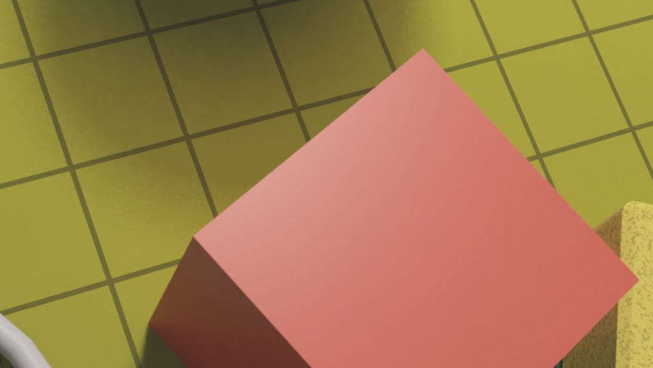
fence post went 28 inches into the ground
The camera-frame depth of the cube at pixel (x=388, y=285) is 9.1 inches.
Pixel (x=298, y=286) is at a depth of 8.9 inches.
